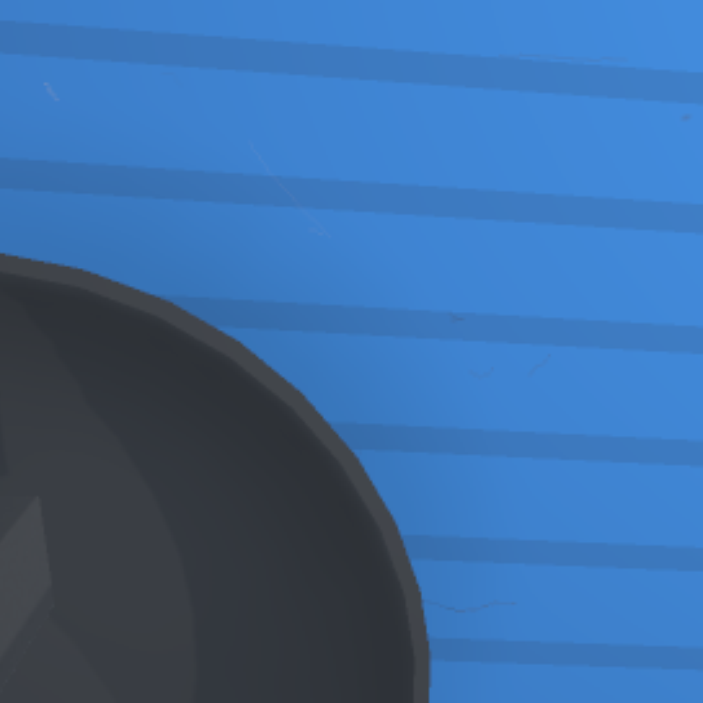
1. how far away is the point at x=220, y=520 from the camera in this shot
219 mm
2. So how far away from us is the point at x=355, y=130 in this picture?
202 mm
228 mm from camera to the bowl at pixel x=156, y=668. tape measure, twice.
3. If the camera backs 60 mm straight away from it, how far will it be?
288 mm
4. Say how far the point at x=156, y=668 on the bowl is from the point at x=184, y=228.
99 mm
